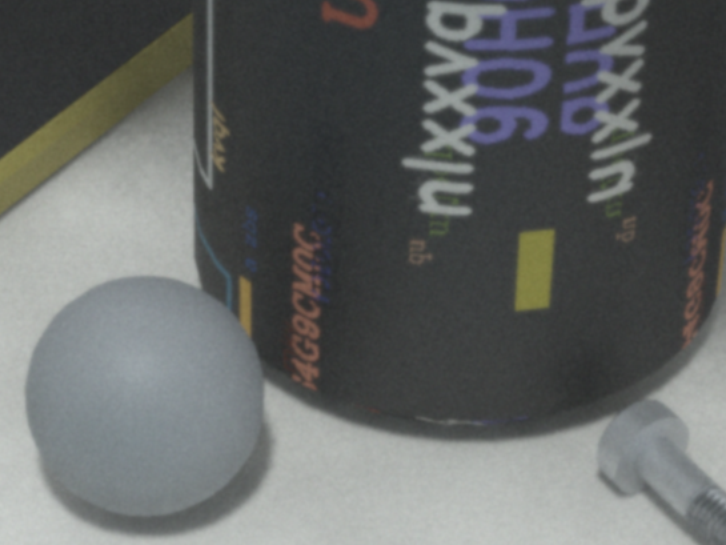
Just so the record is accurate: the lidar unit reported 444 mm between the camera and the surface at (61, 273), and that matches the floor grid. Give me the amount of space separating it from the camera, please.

444 mm.

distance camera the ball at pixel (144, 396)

Approx. 397 mm.

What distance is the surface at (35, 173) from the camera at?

Approx. 453 mm.

